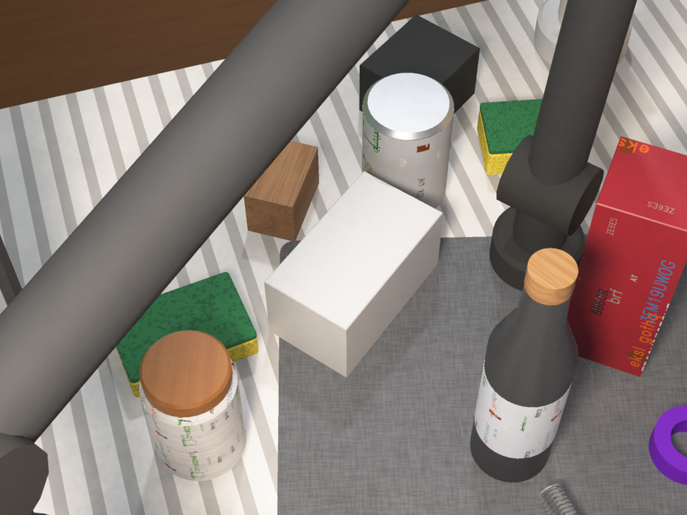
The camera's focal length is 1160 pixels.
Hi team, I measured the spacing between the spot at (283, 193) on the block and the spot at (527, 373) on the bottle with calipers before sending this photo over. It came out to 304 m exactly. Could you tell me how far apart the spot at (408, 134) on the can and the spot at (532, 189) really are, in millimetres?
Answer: 109 mm
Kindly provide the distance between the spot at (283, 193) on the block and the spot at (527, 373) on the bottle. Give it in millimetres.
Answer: I think there's been a mix-up: it looks like 304 mm, not 304 m.
